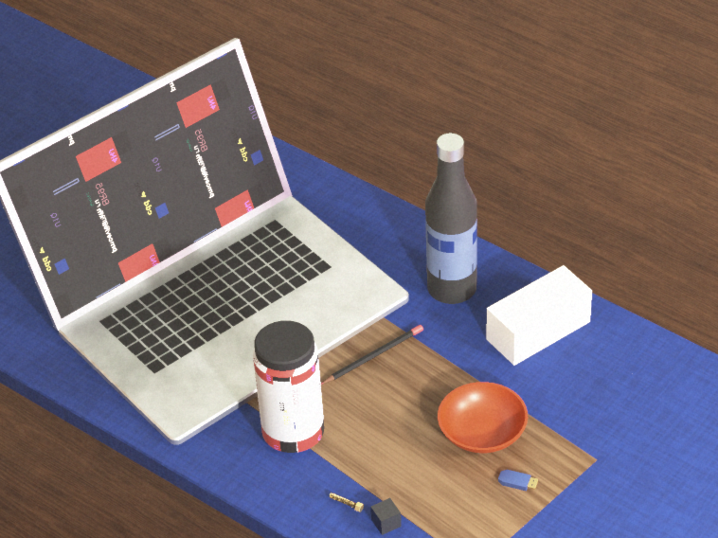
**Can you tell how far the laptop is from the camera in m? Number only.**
2.47

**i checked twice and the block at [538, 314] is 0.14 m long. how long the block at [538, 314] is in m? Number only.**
0.14

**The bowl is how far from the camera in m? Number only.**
2.47

